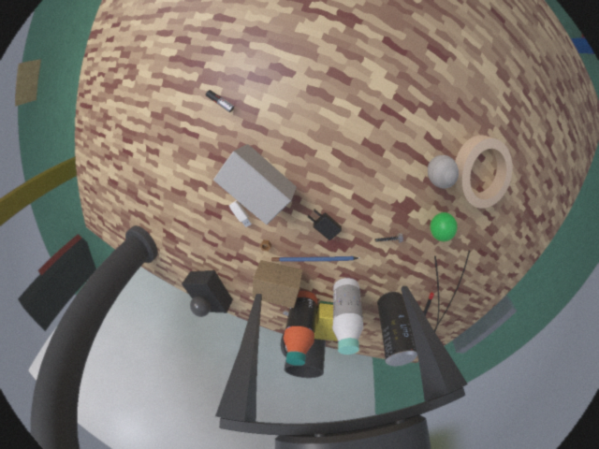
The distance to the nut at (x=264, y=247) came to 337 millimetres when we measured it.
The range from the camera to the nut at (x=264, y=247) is 337 millimetres.
